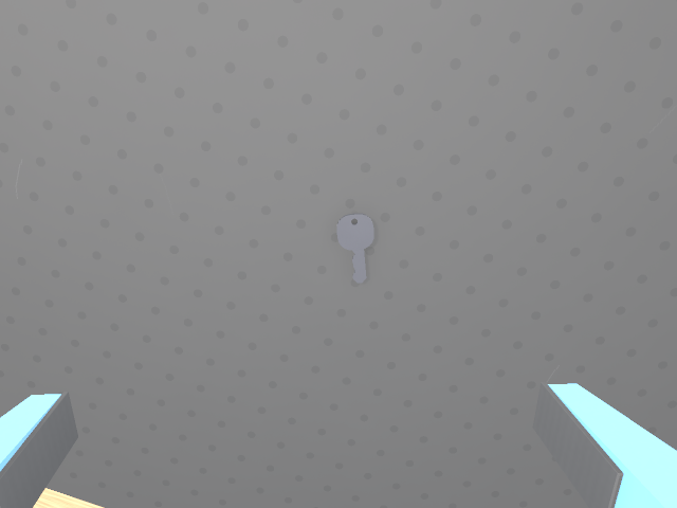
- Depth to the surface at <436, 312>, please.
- The surface at <436, 312> is at a depth of 30.4 cm.
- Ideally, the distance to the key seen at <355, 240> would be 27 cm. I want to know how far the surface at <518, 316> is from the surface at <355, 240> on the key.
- The 3D distance between the surface at <355, 240> on the key and the surface at <518, 316> comes to 12 cm.
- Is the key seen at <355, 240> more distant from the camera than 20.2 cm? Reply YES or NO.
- YES
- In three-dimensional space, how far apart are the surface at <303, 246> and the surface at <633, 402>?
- Going straight from the surface at <303, 246> to the surface at <633, 402> covers 25.2 cm.
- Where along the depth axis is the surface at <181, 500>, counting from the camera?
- The camera is separated from the surface at <181, 500> by 35.2 cm.
